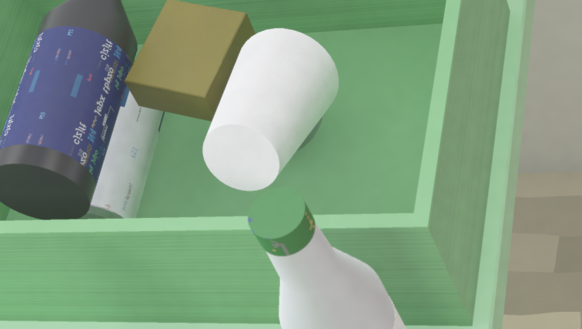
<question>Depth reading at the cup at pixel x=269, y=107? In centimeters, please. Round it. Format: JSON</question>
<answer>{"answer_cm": 85}</answer>
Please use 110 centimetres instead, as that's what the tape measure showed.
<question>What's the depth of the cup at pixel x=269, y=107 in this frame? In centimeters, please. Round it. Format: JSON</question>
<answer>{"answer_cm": 110}</answer>
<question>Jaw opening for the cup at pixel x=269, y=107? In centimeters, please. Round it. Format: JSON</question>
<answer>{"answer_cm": 8}</answer>
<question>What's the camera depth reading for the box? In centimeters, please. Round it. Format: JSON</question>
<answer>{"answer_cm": 122}</answer>
